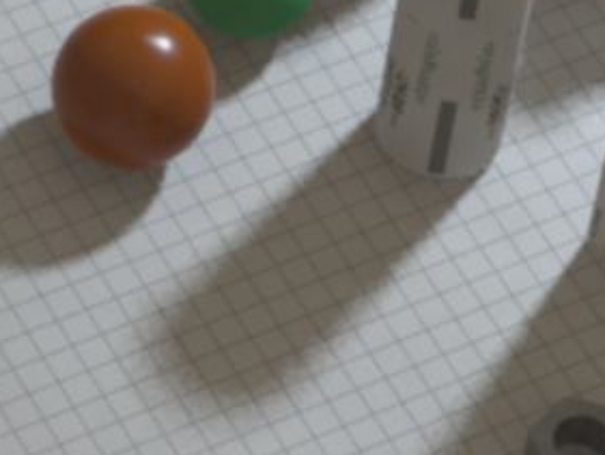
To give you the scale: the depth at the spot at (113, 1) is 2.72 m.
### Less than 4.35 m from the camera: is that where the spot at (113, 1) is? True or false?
true

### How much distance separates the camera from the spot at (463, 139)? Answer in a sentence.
That's 2.66 m.

